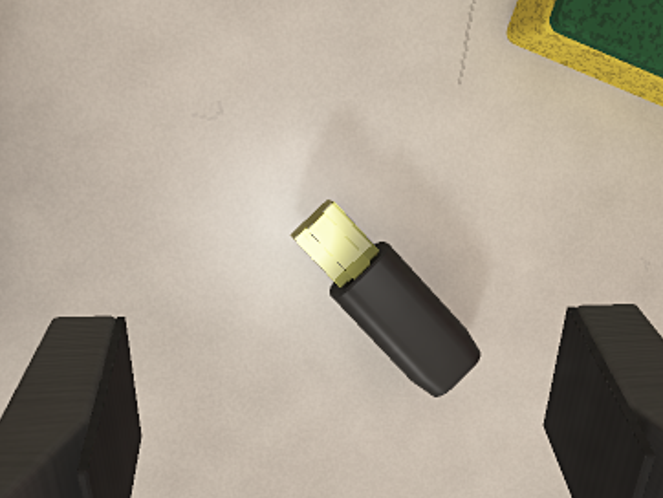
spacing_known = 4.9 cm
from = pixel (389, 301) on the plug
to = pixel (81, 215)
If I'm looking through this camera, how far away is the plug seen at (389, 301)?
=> 12.6 cm
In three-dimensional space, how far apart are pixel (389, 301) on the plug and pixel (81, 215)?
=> 4.9 cm
